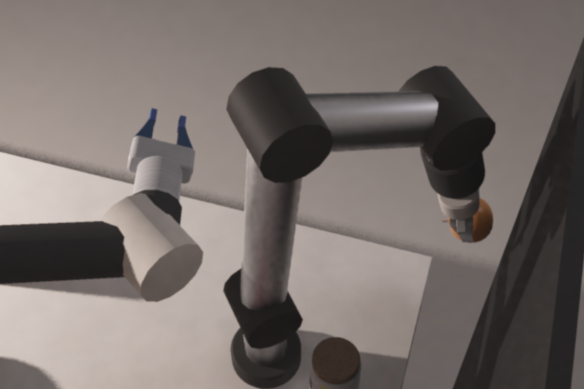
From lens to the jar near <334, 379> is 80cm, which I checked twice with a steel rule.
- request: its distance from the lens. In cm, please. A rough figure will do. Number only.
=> 80
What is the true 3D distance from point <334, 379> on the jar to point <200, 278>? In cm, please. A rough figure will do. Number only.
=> 27
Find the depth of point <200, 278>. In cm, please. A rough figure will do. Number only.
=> 100
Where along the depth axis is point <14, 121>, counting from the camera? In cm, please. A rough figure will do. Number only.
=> 210
